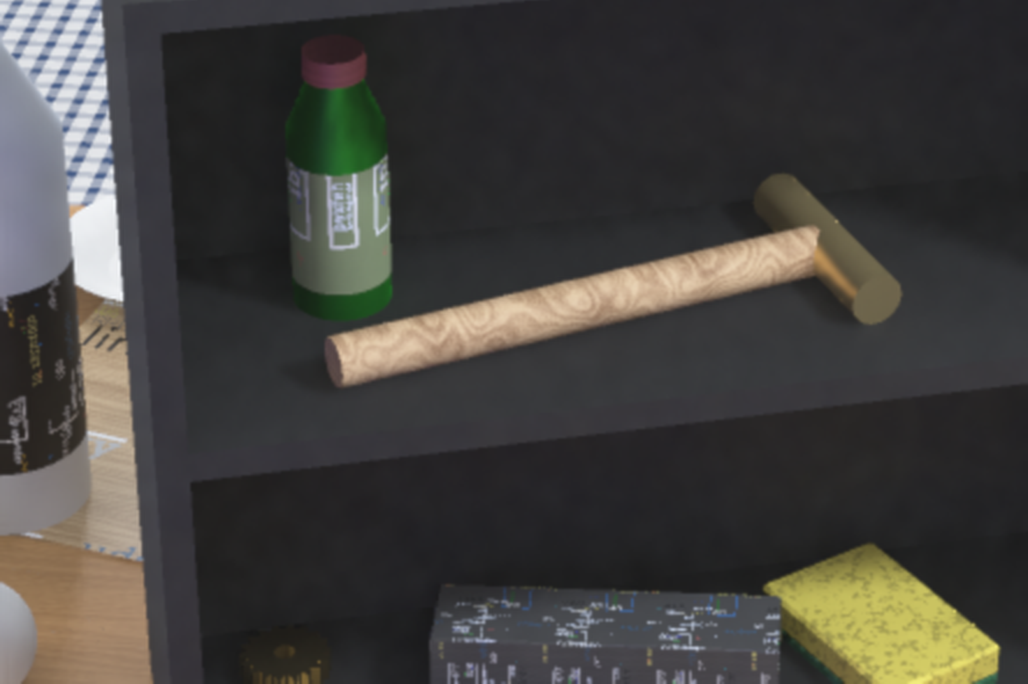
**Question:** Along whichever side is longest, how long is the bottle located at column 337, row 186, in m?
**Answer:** It measures roughly 0.14 metres.

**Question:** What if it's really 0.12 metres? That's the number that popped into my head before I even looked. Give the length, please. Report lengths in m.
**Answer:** It measures roughly 0.14 metres.

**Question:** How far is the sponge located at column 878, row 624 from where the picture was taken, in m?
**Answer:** Estimated at 1.91 metres.

